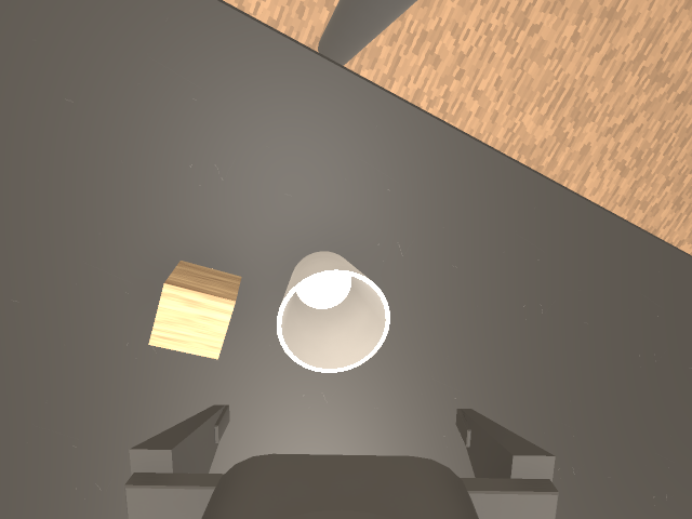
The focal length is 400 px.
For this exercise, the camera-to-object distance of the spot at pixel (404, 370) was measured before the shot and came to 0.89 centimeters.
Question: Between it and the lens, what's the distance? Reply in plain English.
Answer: I think there's been a mix-up: it looks like 38.4 centimeters, not 0.89 centimeters.

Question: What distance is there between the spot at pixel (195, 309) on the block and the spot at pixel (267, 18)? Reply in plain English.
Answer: Approximately 98.9 centimeters.

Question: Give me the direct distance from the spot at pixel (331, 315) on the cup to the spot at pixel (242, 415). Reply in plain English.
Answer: ~13.3 centimeters

